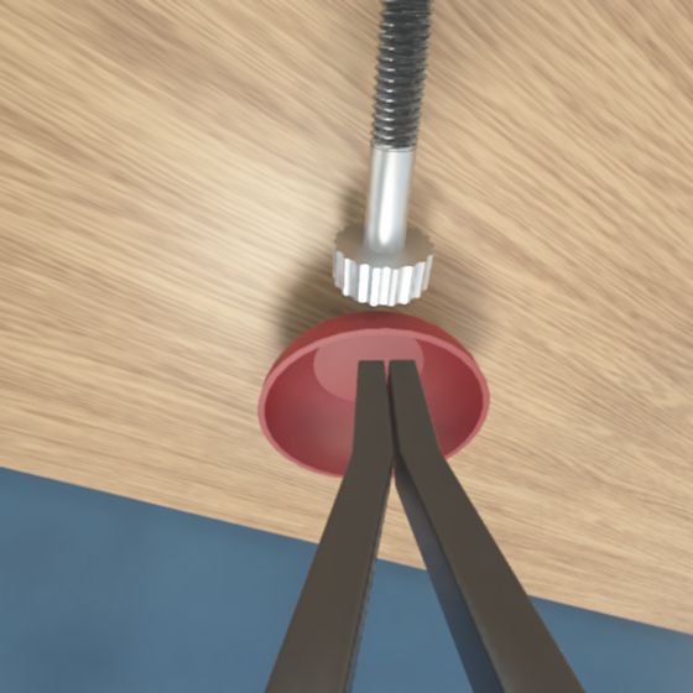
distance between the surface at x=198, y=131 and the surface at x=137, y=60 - 0.03 meters
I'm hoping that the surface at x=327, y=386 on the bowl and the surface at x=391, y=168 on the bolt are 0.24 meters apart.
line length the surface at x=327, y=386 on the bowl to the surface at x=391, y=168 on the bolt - 0.13 meters
